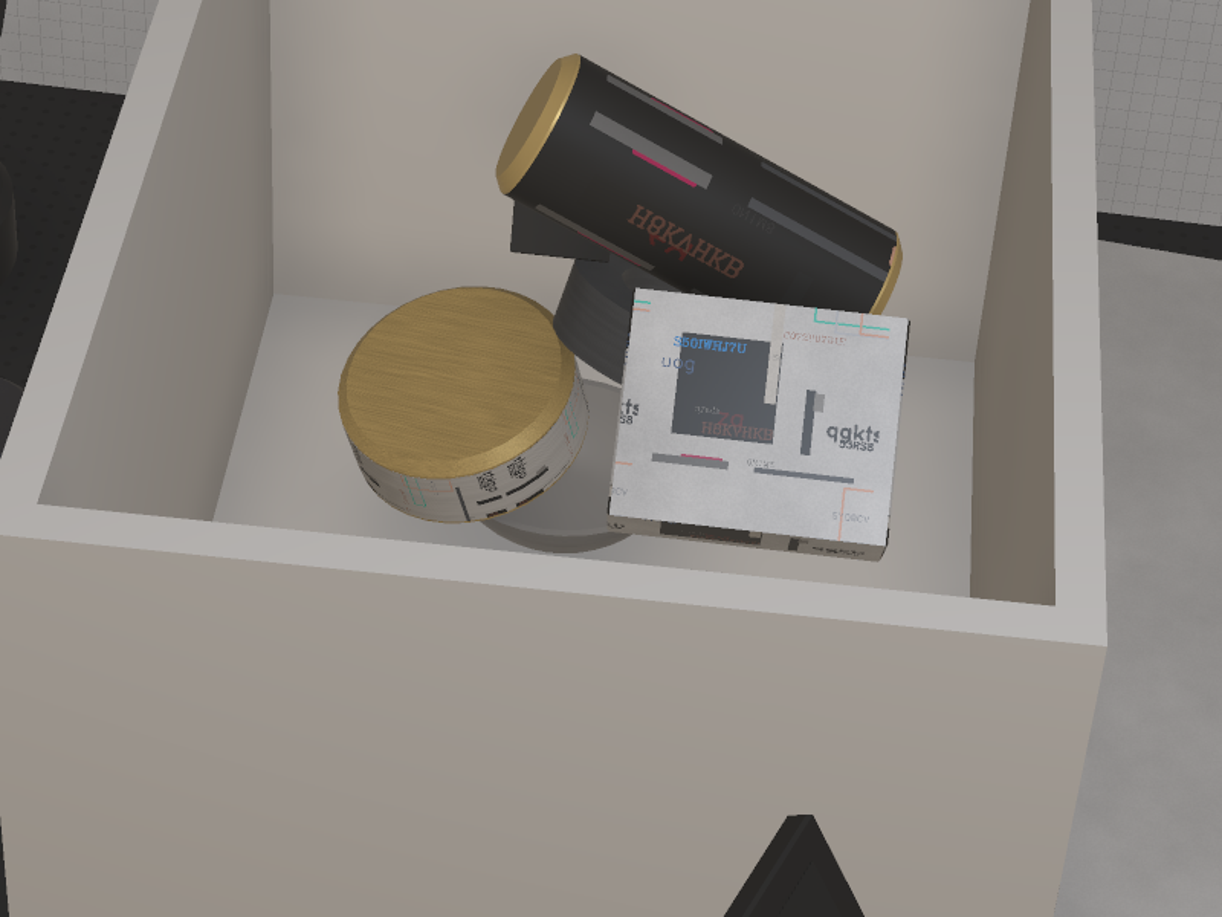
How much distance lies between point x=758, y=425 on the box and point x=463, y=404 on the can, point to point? 0.125m
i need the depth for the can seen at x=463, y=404 1.215m
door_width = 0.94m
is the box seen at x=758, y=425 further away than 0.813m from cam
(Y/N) Y
